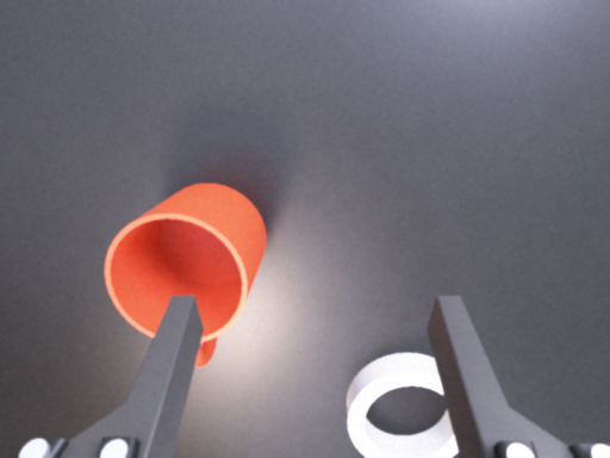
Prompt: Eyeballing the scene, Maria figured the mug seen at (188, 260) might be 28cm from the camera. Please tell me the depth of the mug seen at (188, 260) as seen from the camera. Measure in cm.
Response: 31.8cm.

